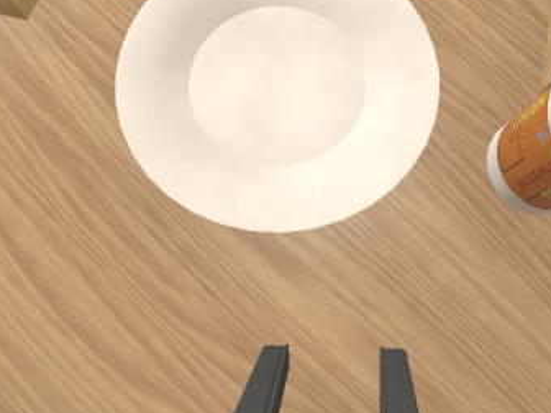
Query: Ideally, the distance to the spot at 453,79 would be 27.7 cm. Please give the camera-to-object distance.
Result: 31.2 cm
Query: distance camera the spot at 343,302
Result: 28.5 cm
